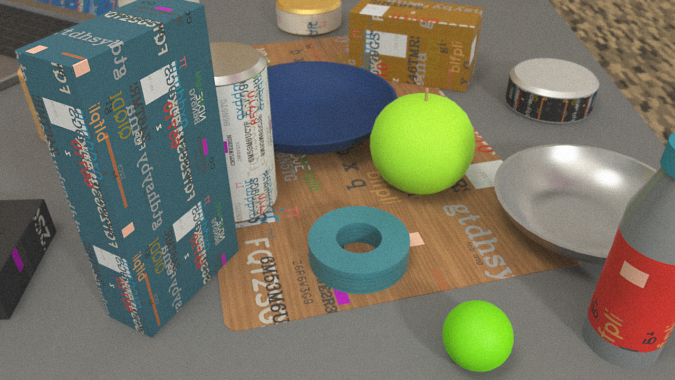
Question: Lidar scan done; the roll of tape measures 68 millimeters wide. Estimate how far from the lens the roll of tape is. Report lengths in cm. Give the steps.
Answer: Real size ≈ 6.8 cm (your figure)
Endpoints: (308, 249), (408, 249)
Size in the image = 408 − 308 = 100 px
Focal length ≈ 580 px
Distance = focal length × real size ÷ size in the image = 580 × 6.8 ÷ 100 = 39.4 cm
